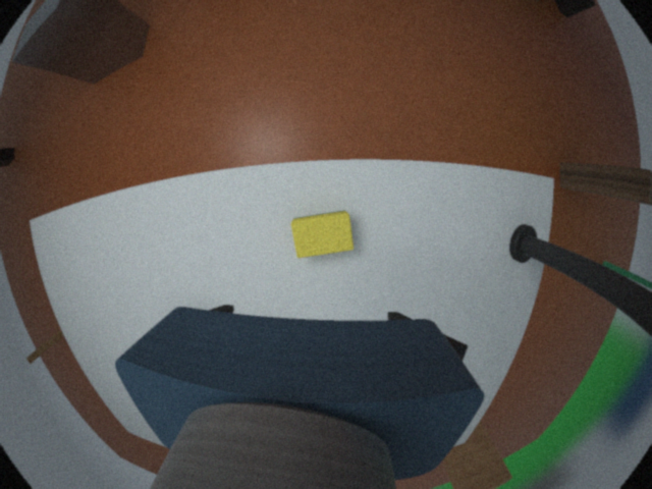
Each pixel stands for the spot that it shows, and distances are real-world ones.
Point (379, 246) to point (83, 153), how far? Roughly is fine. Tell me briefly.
About 181 cm.
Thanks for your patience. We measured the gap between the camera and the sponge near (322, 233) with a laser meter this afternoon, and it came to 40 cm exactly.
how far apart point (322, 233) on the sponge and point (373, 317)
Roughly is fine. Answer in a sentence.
I get 23 cm.
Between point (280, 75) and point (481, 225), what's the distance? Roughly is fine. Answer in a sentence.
It comes to 108 cm.
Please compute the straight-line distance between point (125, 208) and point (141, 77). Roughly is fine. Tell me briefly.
Straight line: 121 cm.
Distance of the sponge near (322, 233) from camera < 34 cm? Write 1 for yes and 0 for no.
0
